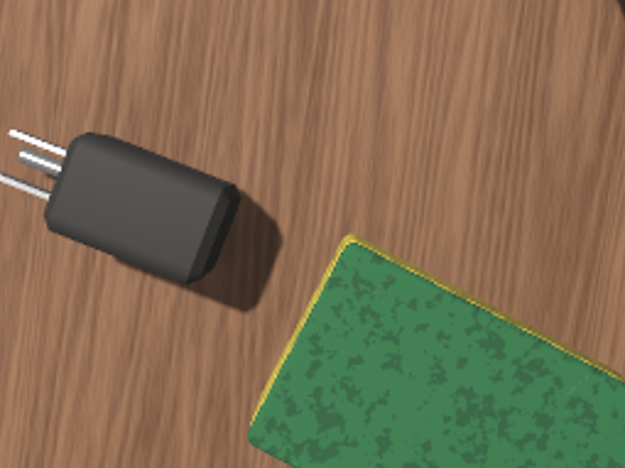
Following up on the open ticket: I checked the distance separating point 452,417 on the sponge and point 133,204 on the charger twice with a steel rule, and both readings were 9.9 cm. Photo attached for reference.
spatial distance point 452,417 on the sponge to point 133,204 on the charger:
9.9 cm
